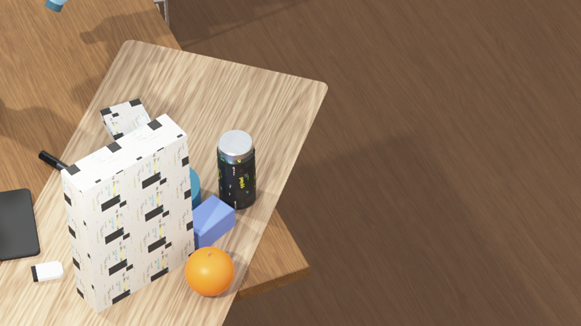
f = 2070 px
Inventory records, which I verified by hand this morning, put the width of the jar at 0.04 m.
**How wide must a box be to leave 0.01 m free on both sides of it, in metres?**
0.06 m.

